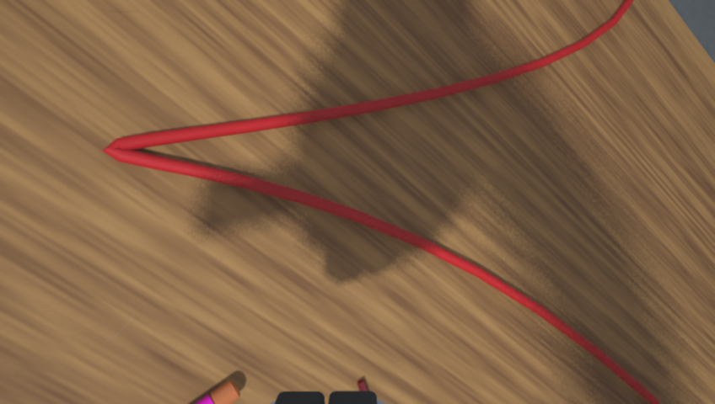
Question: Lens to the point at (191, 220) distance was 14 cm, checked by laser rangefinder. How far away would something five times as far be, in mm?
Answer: 700 mm

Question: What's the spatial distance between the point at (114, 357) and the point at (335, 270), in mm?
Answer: 72 mm

